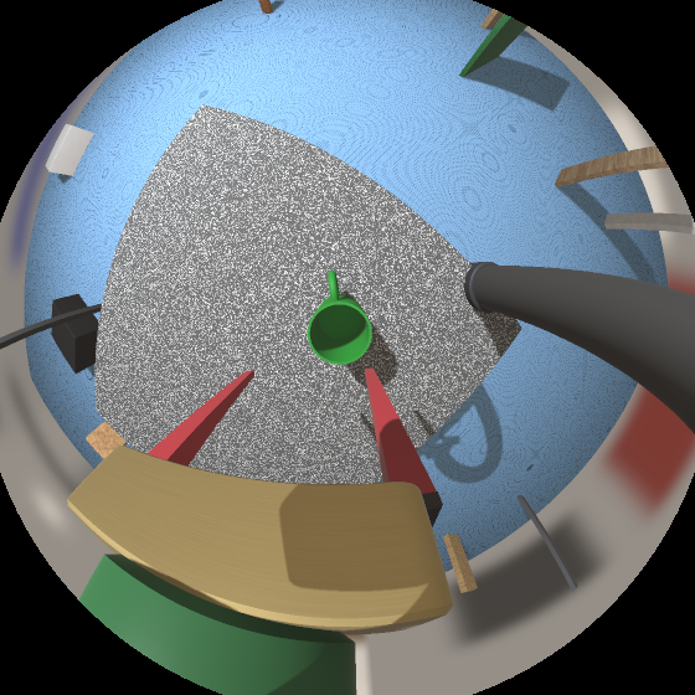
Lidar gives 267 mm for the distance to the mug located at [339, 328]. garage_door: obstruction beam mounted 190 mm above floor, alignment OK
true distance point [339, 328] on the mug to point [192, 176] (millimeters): 296
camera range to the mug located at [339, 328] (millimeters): 267
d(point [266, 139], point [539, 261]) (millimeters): 1159
